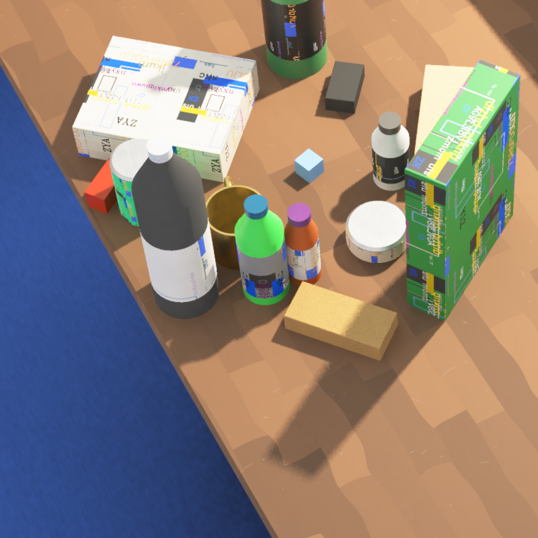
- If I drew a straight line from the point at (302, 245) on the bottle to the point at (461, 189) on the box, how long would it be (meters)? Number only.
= 0.25
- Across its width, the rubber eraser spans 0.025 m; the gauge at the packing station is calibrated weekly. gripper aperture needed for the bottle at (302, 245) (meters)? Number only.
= 0.04
